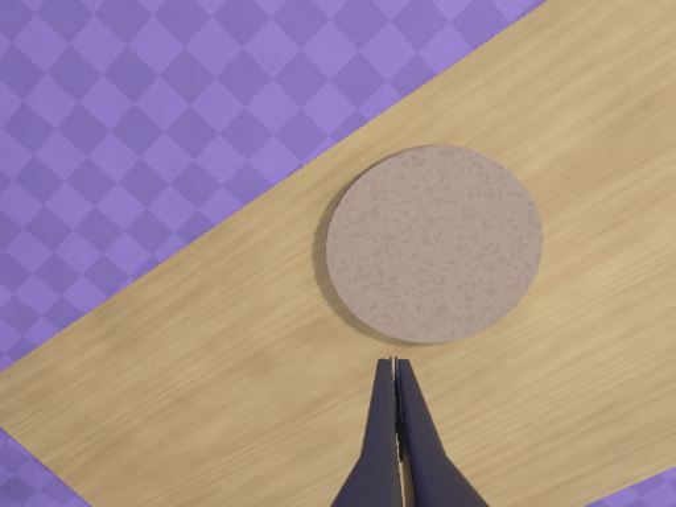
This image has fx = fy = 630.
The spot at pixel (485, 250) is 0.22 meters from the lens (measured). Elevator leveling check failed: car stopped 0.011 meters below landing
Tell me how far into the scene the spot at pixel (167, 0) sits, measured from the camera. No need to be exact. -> 0.19 meters.
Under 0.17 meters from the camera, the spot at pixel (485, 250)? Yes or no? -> No.
